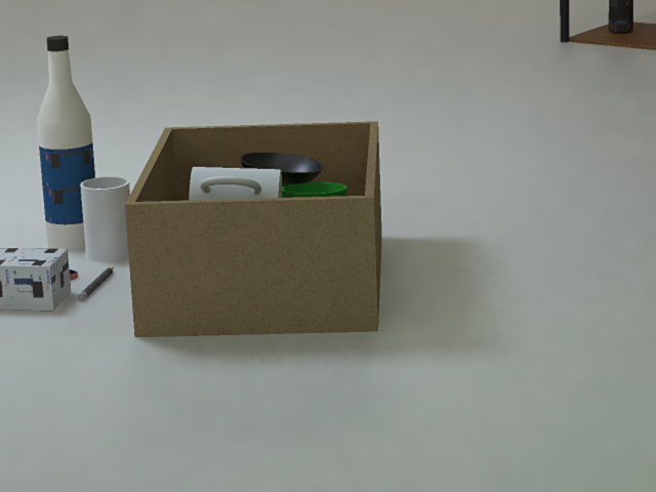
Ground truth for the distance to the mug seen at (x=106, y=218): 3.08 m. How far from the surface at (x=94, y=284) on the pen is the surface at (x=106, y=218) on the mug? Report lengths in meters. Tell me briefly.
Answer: 0.16 m
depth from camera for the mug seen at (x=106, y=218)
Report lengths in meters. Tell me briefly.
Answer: 3.08 m from the camera.
